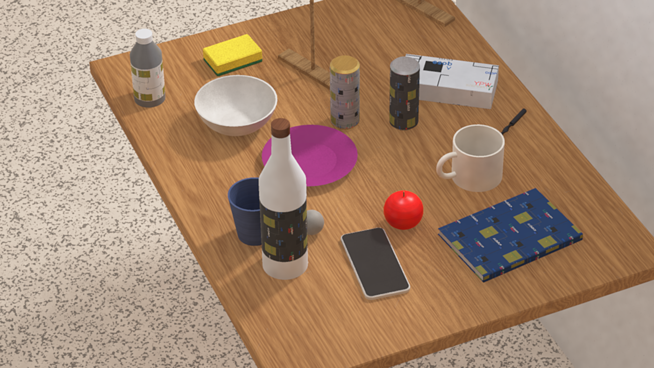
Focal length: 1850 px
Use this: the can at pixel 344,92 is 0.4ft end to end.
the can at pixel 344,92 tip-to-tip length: 0.4ft
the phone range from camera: 8.9ft
